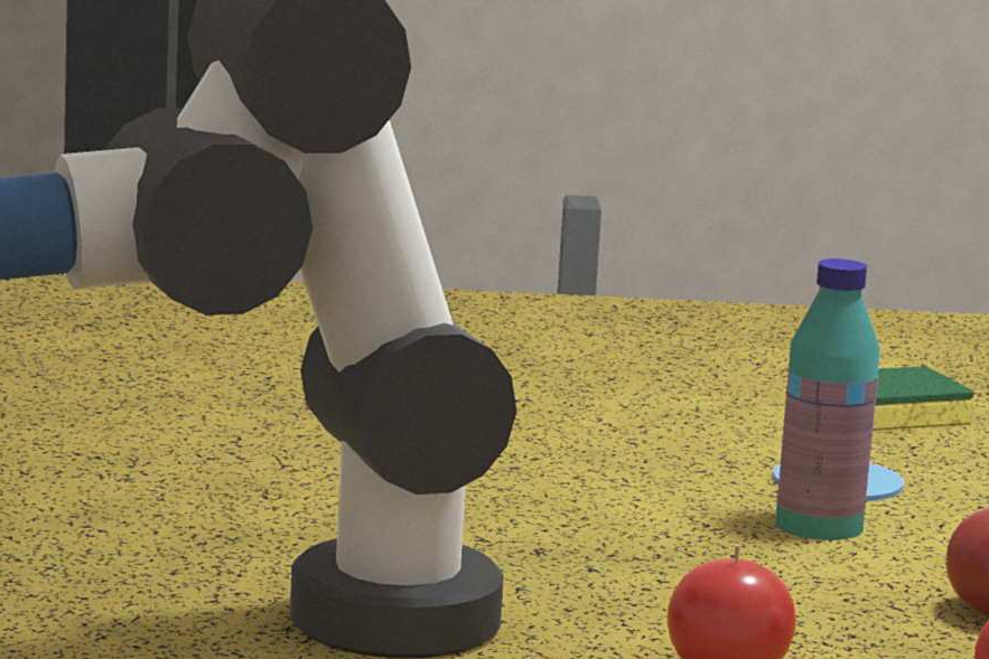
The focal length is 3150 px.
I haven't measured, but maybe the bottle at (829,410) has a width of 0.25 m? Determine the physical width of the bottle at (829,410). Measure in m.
0.05
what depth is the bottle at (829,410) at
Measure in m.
1.93
